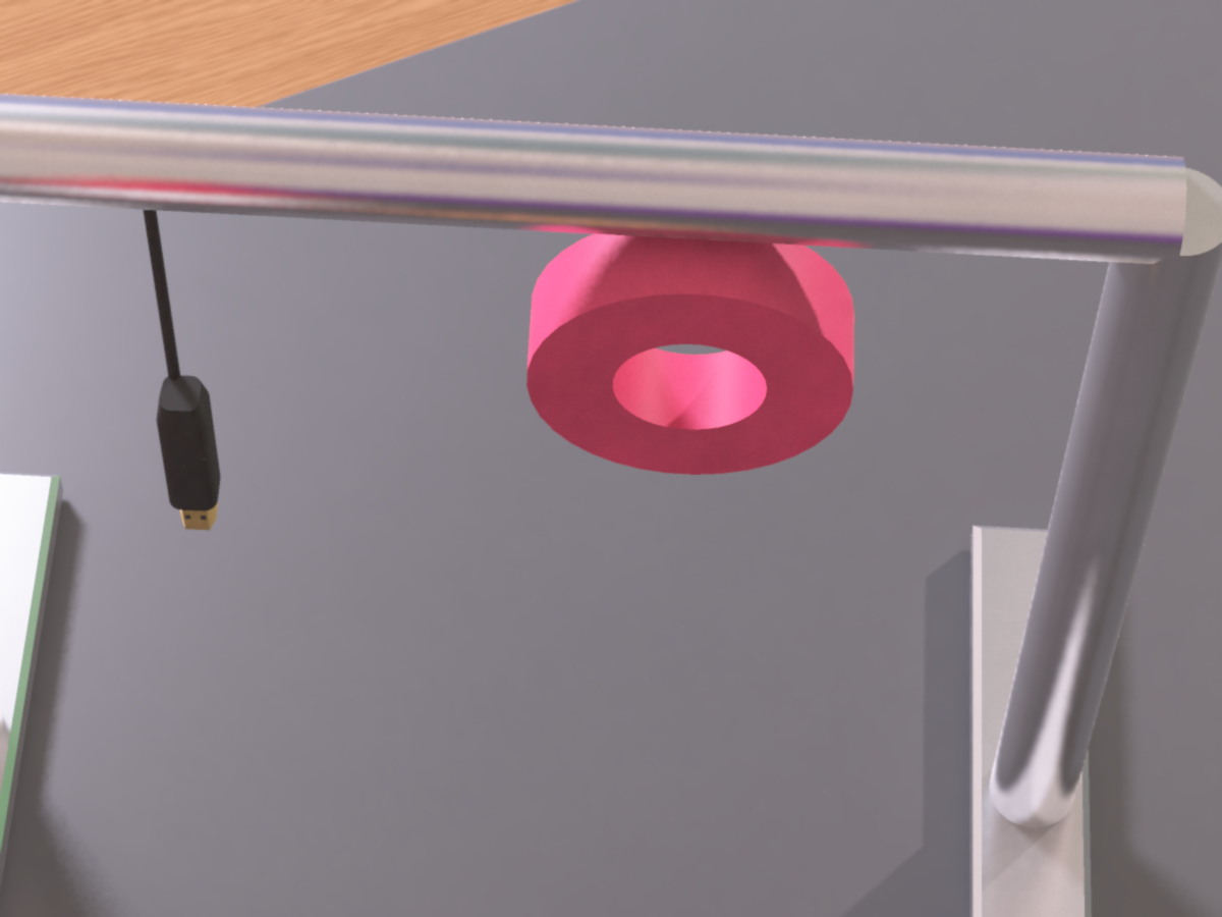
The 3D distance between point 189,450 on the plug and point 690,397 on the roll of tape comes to 11.4 cm.
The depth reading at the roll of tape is 77.6 cm.
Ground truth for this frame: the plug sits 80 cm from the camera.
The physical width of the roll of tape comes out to 6.6 cm.
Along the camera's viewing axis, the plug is 80 cm out.
